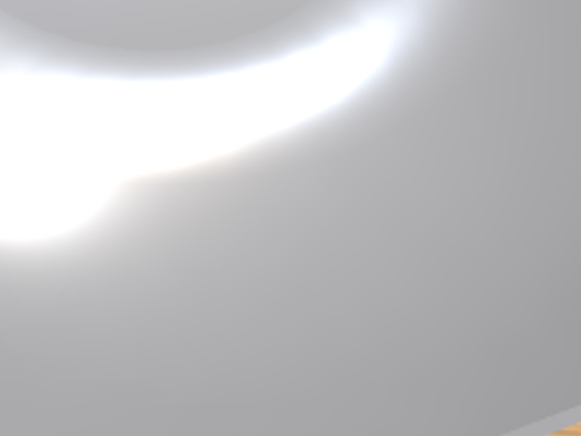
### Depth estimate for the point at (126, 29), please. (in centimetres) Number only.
15.8

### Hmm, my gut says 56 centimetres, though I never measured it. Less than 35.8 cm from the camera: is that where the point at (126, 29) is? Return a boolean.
true

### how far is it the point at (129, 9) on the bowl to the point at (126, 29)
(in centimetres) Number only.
0.3

